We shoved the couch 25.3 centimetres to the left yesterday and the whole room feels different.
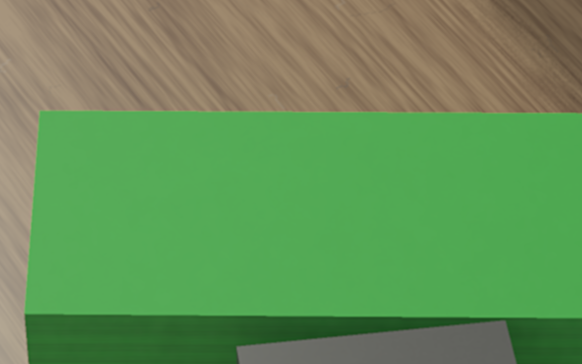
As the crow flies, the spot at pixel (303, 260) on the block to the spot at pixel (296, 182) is 1.7 centimetres.
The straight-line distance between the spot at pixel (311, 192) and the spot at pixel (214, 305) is 2.8 centimetres.
